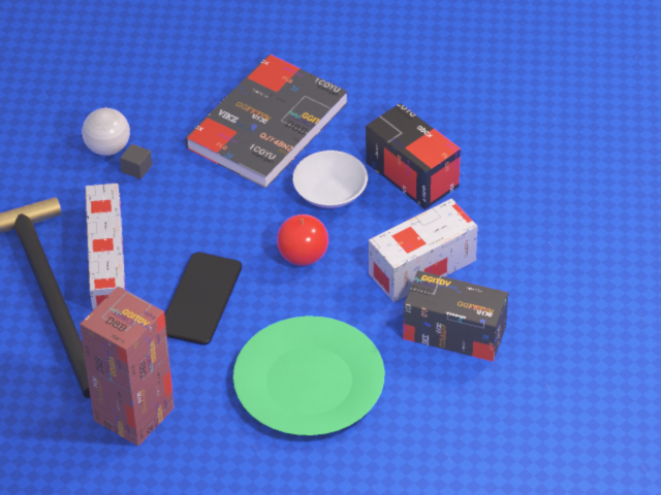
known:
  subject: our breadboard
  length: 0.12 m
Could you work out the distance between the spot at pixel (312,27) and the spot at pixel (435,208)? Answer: Between the spot at pixel (312,27) and the spot at pixel (435,208), the distance is 0.5 m.
